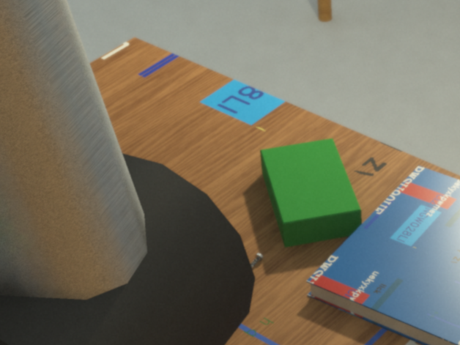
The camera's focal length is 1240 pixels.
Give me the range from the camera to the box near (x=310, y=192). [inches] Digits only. 34.3
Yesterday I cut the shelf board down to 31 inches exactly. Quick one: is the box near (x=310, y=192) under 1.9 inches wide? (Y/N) N.
